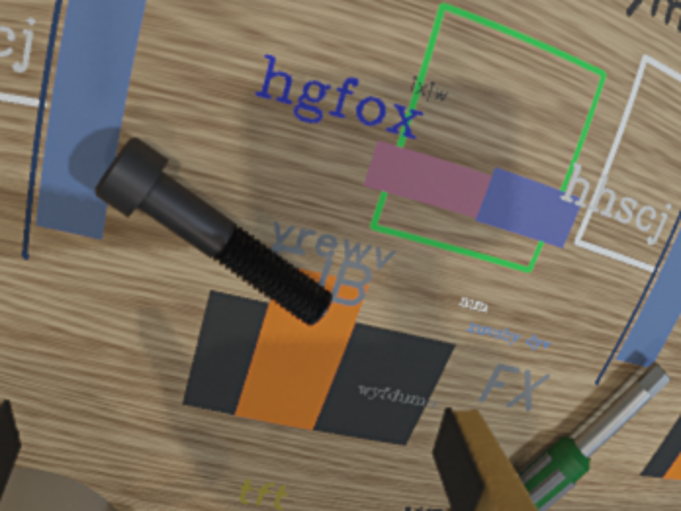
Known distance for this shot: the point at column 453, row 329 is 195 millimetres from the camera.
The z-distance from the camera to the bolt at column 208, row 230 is 153 millimetres.
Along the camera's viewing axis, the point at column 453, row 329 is 195 millimetres out.
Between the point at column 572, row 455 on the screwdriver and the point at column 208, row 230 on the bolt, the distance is 160 millimetres.
